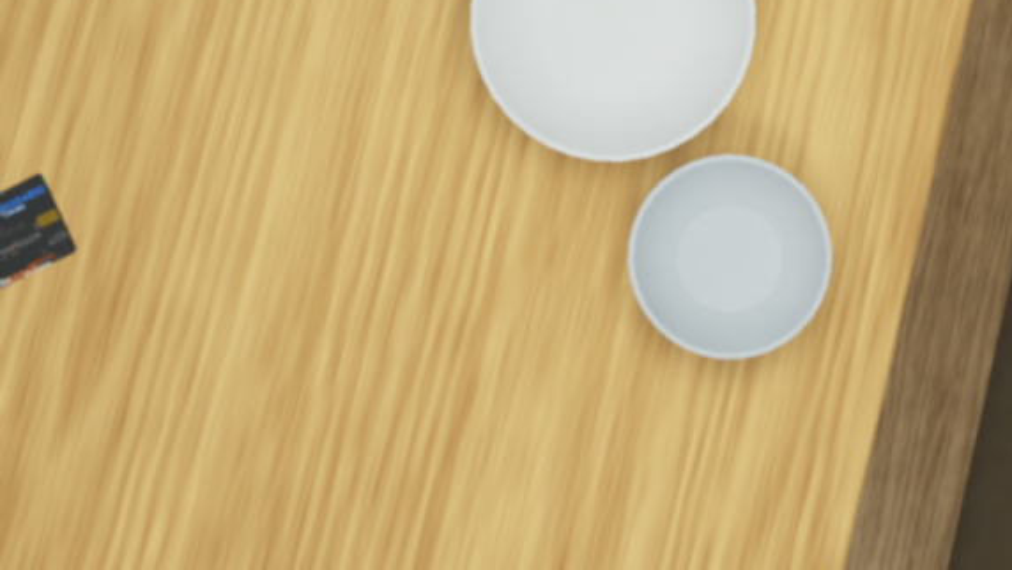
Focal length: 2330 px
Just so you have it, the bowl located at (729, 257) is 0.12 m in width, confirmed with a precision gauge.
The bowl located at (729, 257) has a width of 0.12 m.
